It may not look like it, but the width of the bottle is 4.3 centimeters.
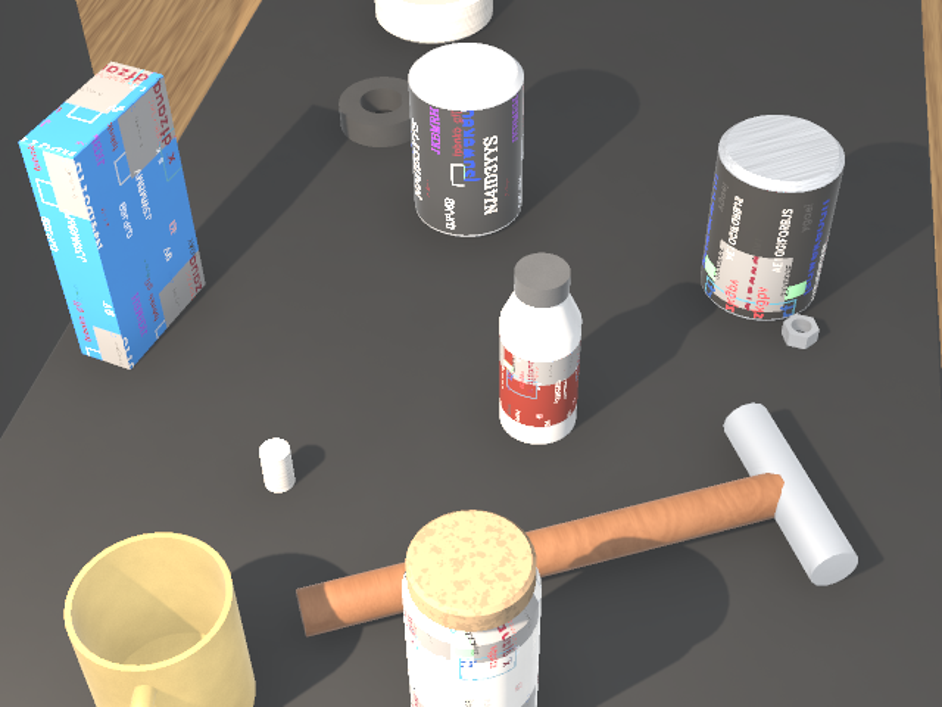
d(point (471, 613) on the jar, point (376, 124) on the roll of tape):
50.8 centimeters.
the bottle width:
4.3 centimeters.
